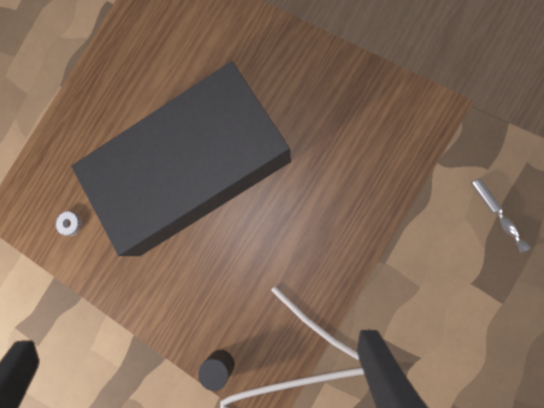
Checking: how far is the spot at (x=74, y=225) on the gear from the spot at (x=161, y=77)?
213 millimeters

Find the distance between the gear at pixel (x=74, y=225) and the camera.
468 millimeters

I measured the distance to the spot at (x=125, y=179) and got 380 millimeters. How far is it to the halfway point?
190 millimeters

